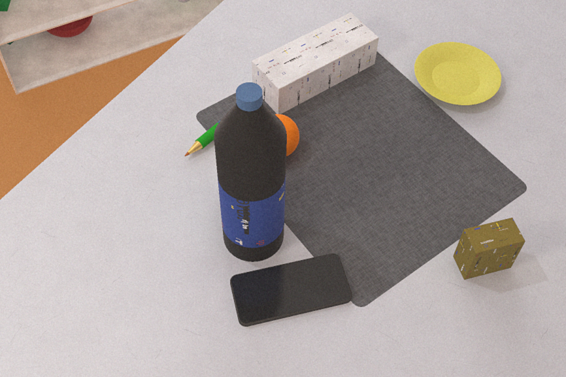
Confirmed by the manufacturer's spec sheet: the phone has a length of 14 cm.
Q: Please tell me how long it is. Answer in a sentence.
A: The span of the phone along its longest direction is 14 cm.
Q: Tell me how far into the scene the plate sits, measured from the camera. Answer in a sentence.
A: The plate sits 111.8 cm from the camera.
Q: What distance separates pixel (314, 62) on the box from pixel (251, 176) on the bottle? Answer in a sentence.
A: Taking depth into account, pixel (314, 62) on the box and pixel (251, 176) on the bottle are 32.9 cm apart.
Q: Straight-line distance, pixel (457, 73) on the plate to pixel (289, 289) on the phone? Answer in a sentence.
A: The vector from pixel (457, 73) on the plate to pixel (289, 289) on the phone has a length of 45.1 cm.
